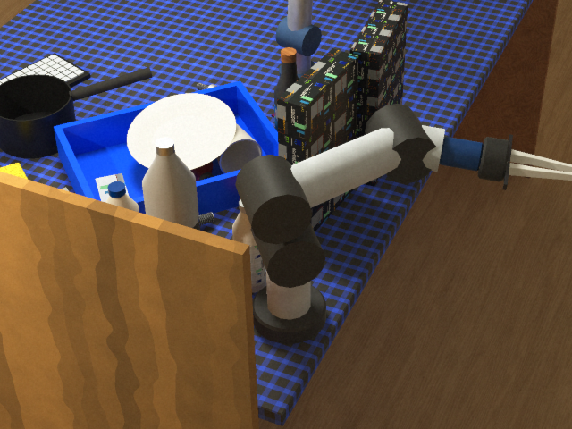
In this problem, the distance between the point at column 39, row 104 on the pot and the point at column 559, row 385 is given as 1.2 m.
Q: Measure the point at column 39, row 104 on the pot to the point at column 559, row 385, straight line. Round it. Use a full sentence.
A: The Euclidean distance from the point at column 39, row 104 on the pot to the point at column 559, row 385 measures 1.2 m.
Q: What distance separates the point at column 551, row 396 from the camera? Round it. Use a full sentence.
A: The camera is separated from the point at column 551, row 396 by 2.3 m.
